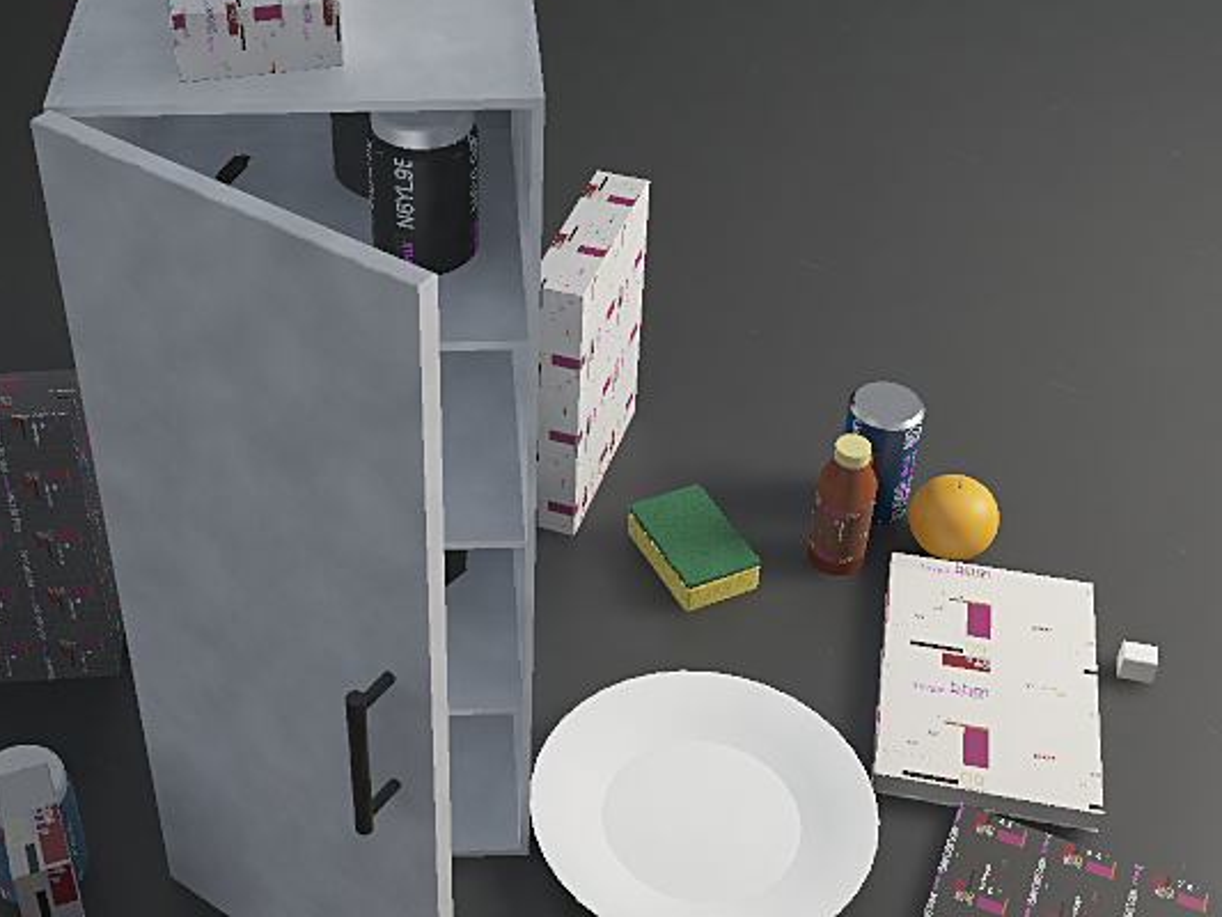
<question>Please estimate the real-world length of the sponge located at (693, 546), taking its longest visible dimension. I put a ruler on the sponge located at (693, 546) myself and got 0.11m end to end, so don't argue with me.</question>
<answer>0.11m</answer>
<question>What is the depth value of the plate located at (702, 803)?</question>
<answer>1.32m</answer>
